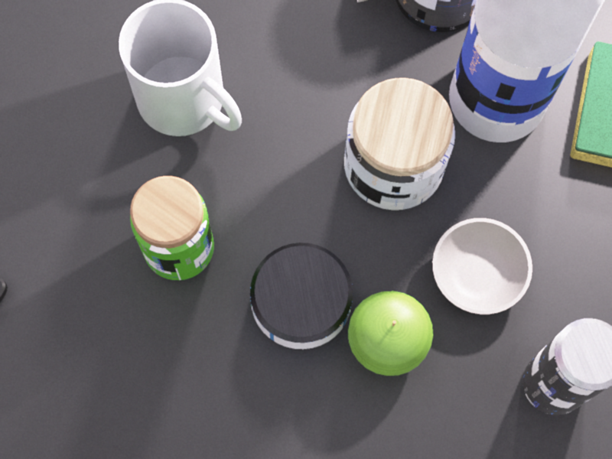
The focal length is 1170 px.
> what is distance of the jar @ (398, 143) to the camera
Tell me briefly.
It's about 93.7 centimetres away.
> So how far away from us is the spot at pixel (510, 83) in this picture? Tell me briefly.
Roughly 92.5 centimetres.
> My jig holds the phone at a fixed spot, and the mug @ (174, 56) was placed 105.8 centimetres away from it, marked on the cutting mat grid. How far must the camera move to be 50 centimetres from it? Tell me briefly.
That comes to 55.8 centimetres.
